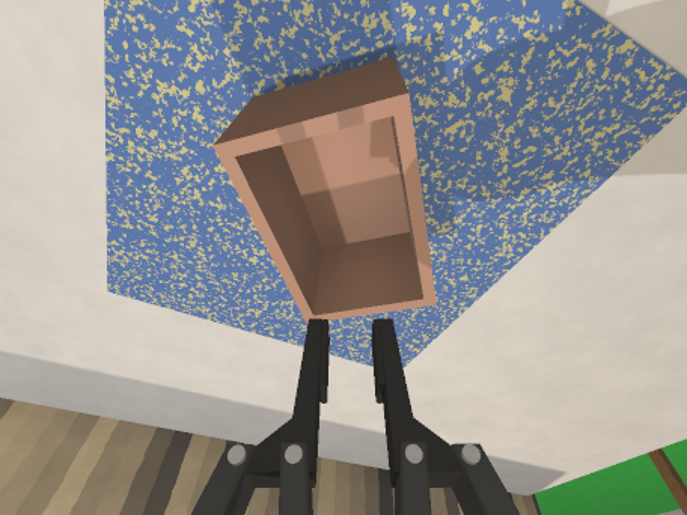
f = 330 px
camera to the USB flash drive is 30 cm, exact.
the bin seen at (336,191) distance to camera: 23.7 cm.
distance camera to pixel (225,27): 17.8 cm.
